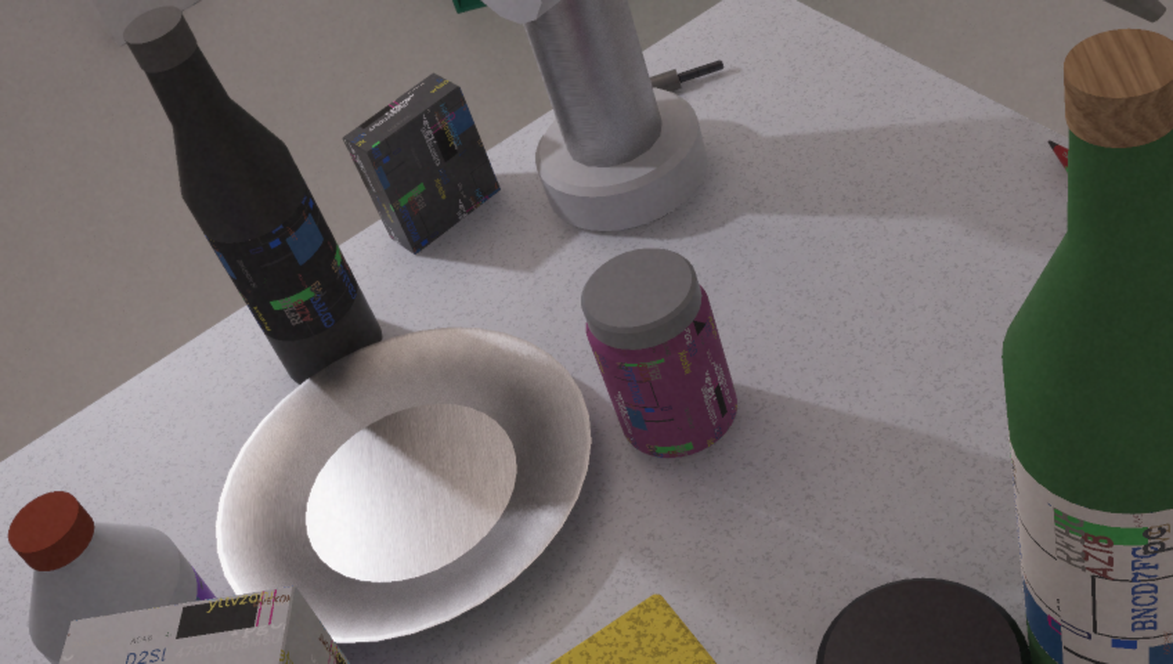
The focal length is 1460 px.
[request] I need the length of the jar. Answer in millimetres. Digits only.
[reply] 105
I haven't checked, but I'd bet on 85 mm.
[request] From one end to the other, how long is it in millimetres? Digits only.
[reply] 105
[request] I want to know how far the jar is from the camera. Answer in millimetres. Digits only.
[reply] 675
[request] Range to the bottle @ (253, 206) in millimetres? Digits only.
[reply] 744
